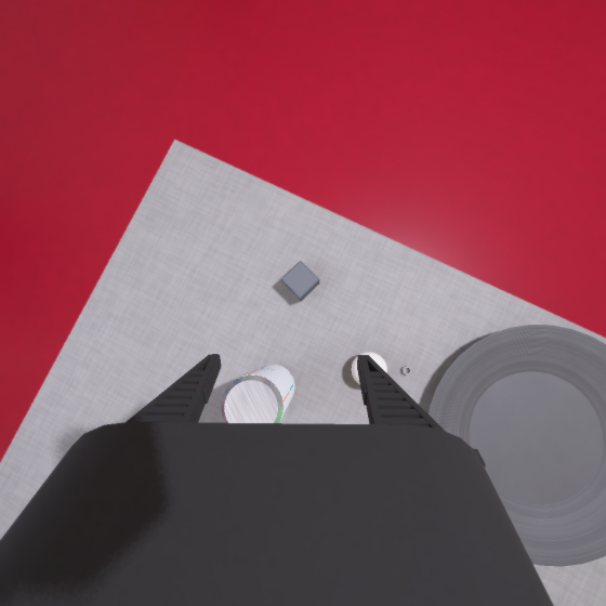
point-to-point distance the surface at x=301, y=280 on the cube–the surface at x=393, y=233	1.008 metres.
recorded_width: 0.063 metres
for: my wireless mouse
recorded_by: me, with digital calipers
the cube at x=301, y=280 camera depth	0.412 metres.
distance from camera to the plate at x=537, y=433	0.409 metres.
